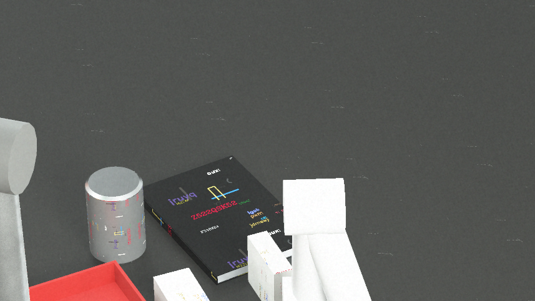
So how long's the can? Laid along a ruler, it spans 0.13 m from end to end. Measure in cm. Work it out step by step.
Real size ≈ 13.0 cm (as stated)
Answer: 13.0 cm
